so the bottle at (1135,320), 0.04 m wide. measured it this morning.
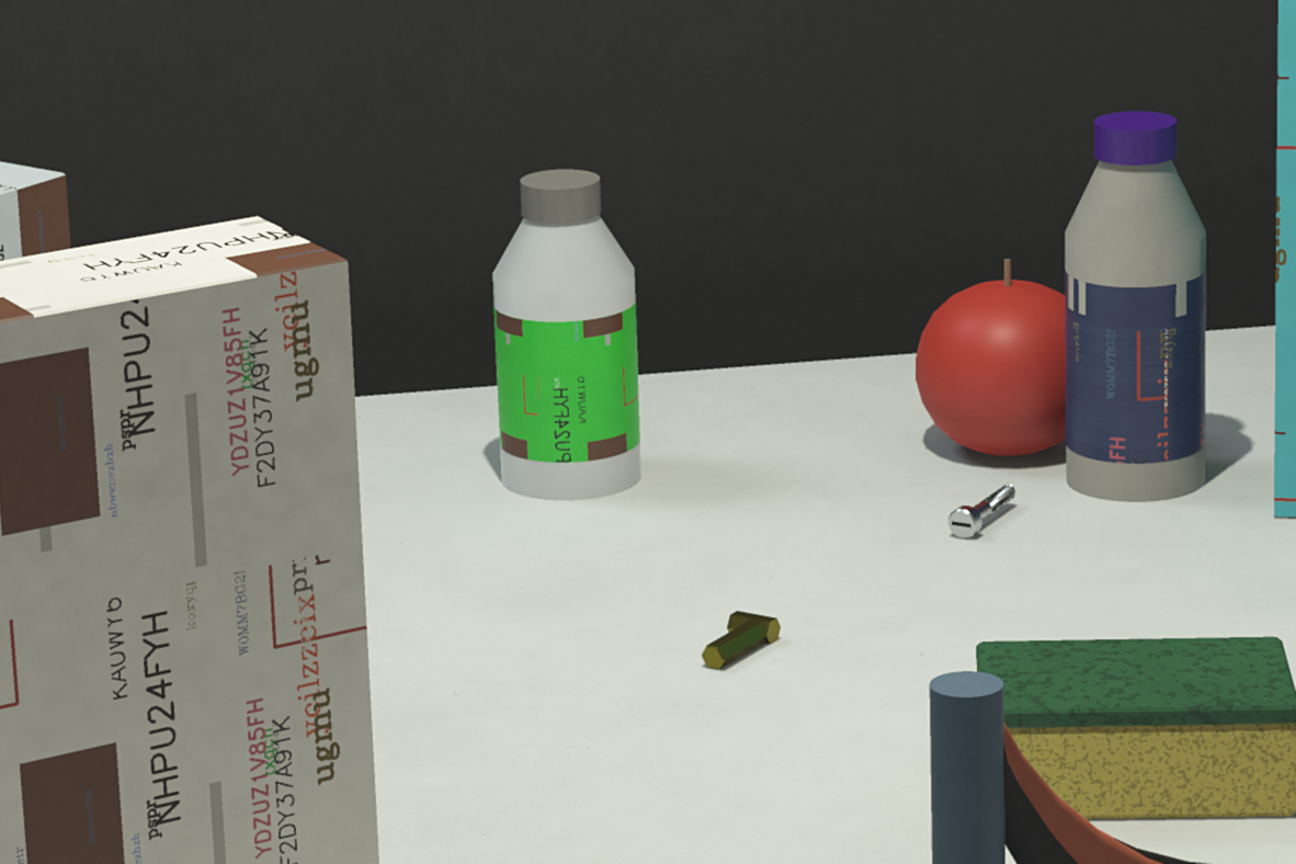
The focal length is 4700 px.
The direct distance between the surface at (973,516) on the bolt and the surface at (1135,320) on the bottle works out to 0.07 m.
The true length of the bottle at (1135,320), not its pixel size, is 0.11 m.
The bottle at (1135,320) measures 0.04 m across.
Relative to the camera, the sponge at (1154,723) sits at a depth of 1.13 m.
